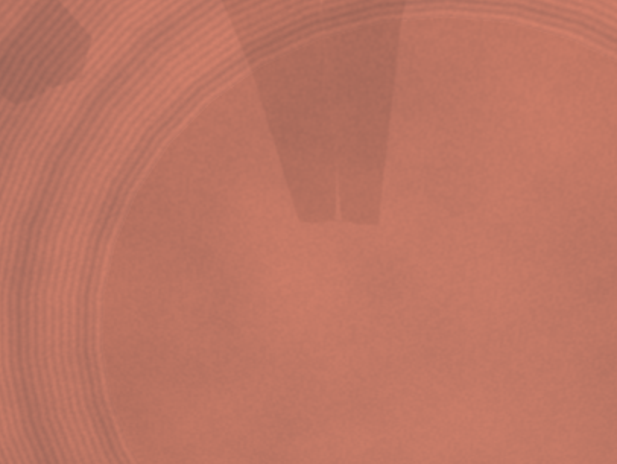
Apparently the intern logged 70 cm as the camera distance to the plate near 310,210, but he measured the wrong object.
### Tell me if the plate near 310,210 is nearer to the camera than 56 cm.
yep

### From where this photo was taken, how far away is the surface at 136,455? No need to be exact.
Depth: 15 cm.

